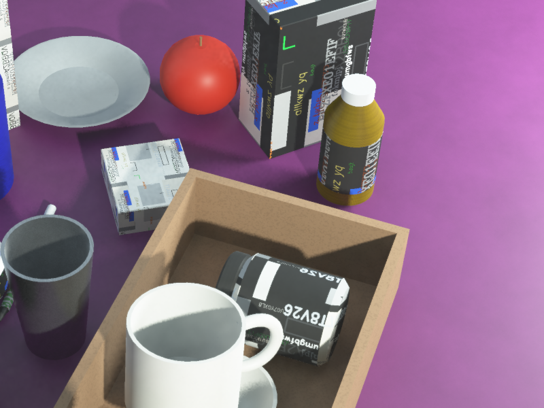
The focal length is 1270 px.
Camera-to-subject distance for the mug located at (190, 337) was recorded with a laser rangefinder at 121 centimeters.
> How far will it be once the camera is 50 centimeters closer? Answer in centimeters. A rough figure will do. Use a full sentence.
Going by the figure you gave, it's 71 centimeters.
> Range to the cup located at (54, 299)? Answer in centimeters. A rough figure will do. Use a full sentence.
The cup located at (54, 299) has a depth from the camera of 118 centimeters.
